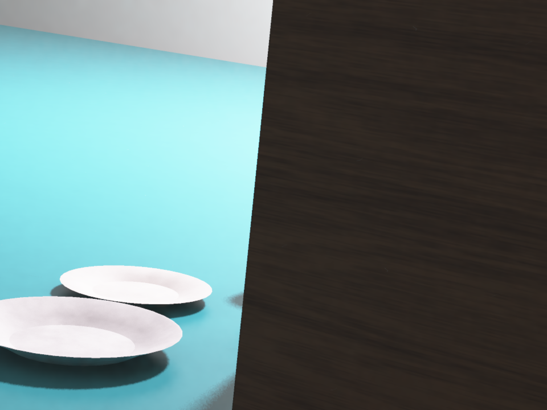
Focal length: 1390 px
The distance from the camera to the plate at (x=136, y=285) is 179 cm.
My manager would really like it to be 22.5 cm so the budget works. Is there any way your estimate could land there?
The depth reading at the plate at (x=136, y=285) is 179 cm.
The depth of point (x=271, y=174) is 117.6 cm.
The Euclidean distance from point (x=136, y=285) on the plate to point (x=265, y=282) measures 62.5 cm.
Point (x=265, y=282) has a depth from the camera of 118.9 cm.
